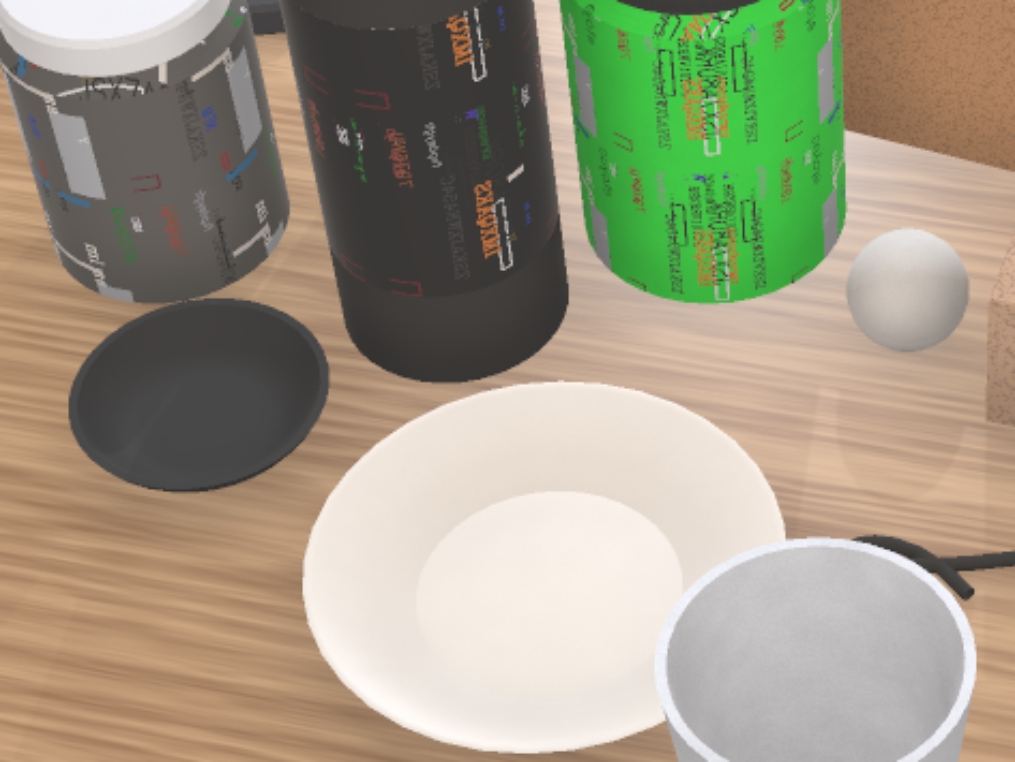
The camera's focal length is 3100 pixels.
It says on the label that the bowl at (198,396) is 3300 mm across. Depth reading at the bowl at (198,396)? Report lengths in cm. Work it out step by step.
3300 mm can't be right, so I'll go by the picture.
Actual size: about 8.3 cm
Endpoints: (69, 396), (327, 396)
Size in pixels = 327 - 69 = 258 px
Depth = focal length * actual size / size in pixels = 3100 * 8.3 / 258 = 99.7 cm
